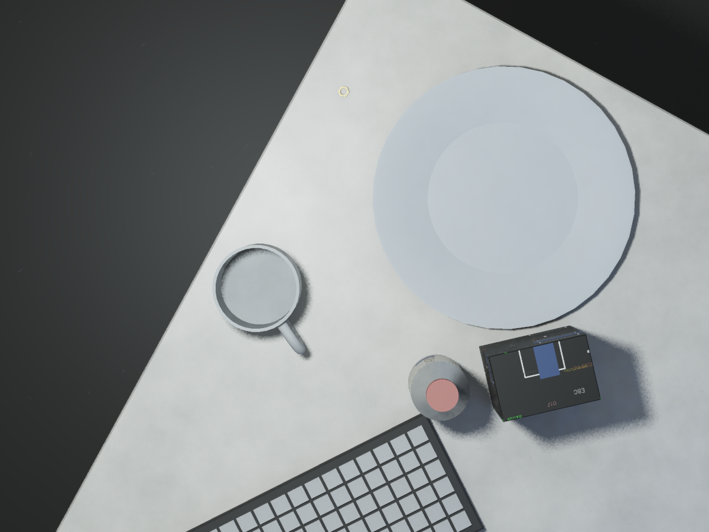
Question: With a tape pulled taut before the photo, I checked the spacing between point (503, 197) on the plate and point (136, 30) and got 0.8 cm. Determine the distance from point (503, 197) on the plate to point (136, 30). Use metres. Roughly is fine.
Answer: That 0.8 cm doesn't fit this picture. I'd estimate 0.8m.

